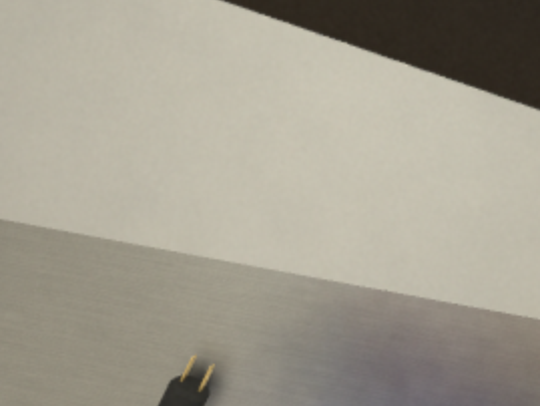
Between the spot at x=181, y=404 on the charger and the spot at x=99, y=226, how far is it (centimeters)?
12.6 cm

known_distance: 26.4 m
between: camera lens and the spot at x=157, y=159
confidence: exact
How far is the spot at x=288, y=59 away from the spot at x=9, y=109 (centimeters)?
18.4 cm

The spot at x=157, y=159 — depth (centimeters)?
It looks closer to 26.4 cm, so I'd double-check that 26.4 m.

